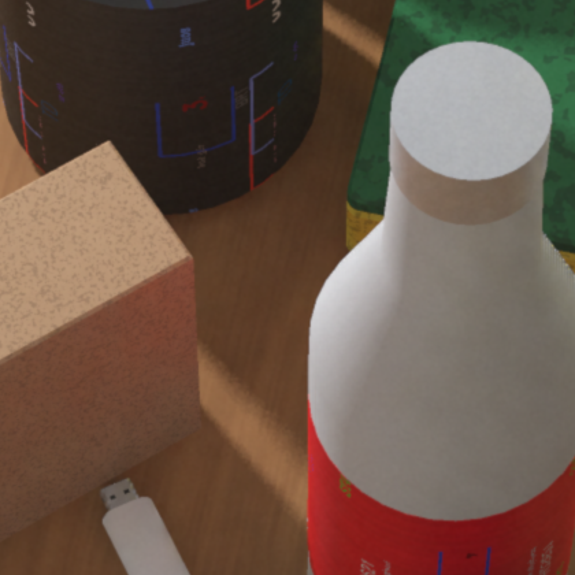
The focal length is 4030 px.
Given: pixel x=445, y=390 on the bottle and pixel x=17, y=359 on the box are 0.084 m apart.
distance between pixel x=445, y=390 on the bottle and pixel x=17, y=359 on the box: 0.084 m
